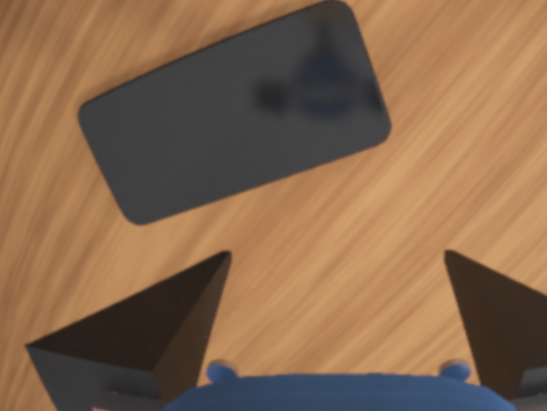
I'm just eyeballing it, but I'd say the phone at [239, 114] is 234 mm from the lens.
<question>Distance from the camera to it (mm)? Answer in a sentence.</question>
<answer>I'd estimate 212 mm.</answer>
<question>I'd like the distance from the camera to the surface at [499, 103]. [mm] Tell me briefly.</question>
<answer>Around 202 mm.</answer>
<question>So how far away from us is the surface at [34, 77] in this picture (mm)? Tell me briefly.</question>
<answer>Around 225 mm.</answer>
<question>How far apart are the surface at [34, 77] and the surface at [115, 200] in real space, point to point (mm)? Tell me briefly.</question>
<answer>Somewhere around 87 mm.</answer>
